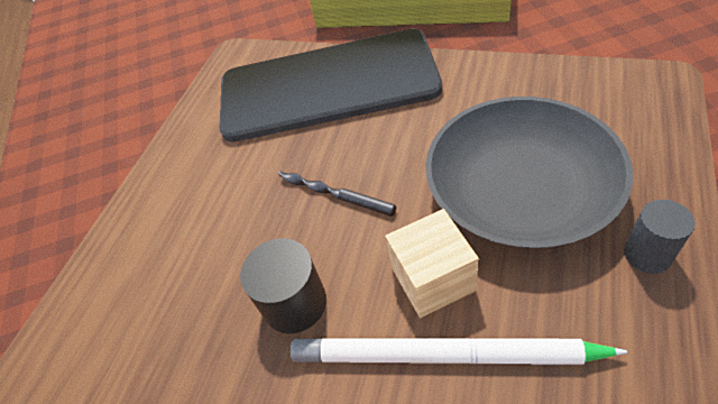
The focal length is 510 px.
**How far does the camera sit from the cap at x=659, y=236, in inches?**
I'd say 9in.

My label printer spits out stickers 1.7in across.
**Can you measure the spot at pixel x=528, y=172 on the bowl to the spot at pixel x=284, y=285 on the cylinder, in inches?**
Approximately 6in.

